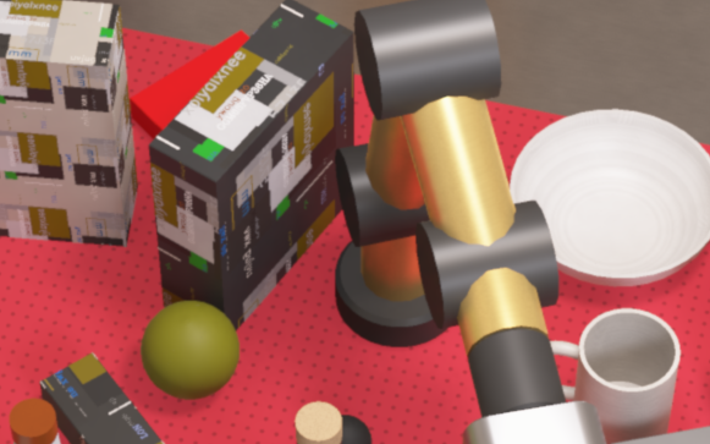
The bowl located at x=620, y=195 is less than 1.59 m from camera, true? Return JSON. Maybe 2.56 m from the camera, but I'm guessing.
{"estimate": false}
